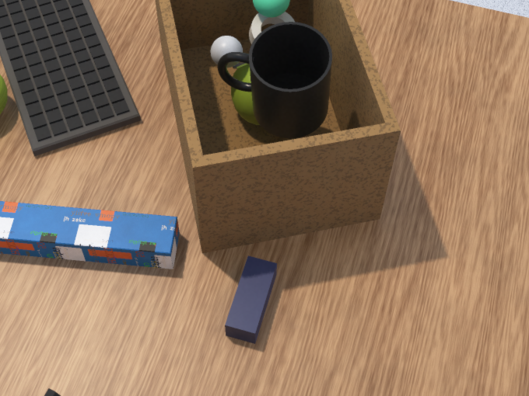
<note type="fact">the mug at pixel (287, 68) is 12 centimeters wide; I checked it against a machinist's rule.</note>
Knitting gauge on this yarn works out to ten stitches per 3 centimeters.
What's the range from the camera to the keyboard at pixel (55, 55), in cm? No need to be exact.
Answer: 127
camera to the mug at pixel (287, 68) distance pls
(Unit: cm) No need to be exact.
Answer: 114
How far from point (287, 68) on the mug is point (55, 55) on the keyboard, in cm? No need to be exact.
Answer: 37
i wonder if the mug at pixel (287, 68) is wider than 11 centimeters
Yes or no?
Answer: yes
